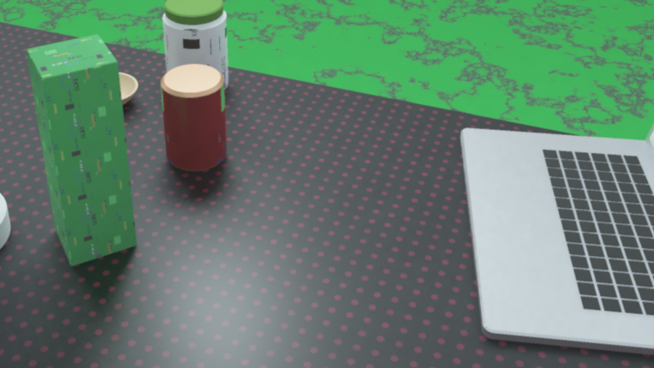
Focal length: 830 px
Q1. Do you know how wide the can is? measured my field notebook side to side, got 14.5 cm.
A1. about 7.2 cm

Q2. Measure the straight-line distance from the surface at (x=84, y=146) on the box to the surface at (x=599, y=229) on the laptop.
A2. about 54.3 cm

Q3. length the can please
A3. about 12.6 cm

